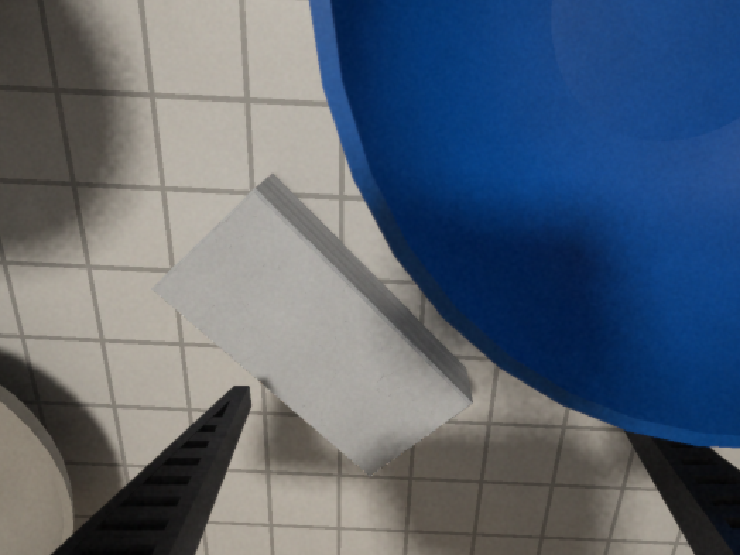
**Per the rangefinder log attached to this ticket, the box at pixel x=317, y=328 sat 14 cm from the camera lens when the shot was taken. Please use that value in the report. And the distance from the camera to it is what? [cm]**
14 cm, going by the figure you gave.

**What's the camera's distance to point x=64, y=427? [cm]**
Depth: 18.4 cm.

